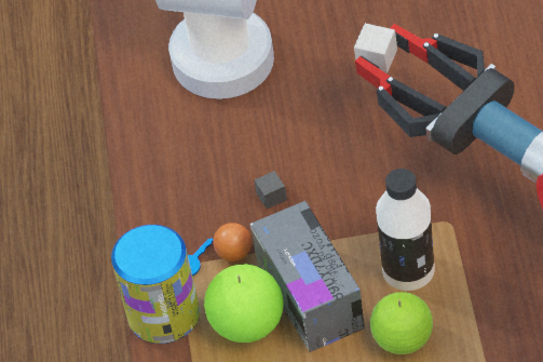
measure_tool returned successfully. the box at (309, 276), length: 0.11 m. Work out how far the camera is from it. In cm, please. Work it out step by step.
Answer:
Real span = 11.0 cm (given)
Edge pixels: (272, 214), (344, 336)
Span in pixels = sqrt((344 - 272)^2 + (336 - 214)^2) = 142 px
Focal length: about 2210 px
Distance = focal length * real span / span in pixels = 2210 * 11.0 / 142 = 171.2 cm
